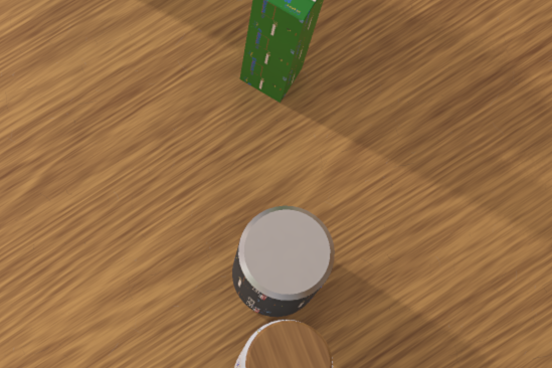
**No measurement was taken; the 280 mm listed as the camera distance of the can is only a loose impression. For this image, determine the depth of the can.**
882 mm.

